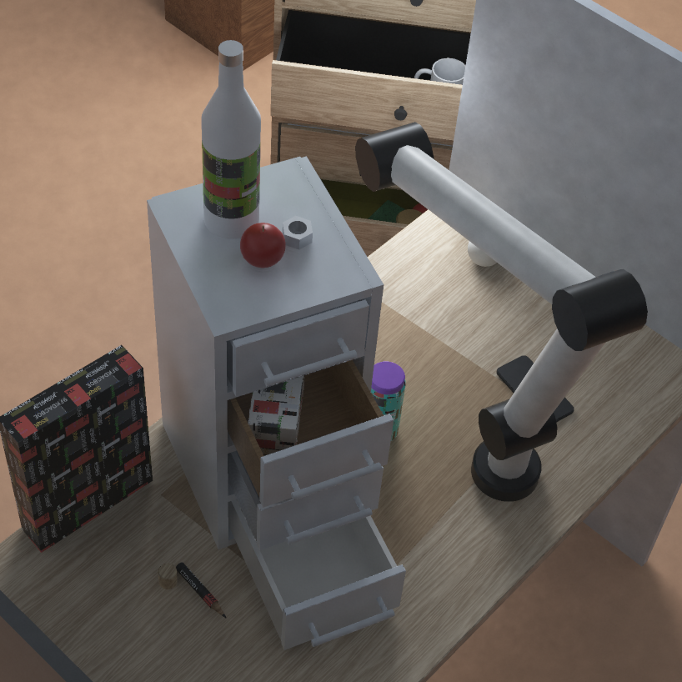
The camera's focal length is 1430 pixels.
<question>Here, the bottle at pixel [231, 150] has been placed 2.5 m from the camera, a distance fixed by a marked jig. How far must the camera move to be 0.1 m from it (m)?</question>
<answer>2.4 m</answer>
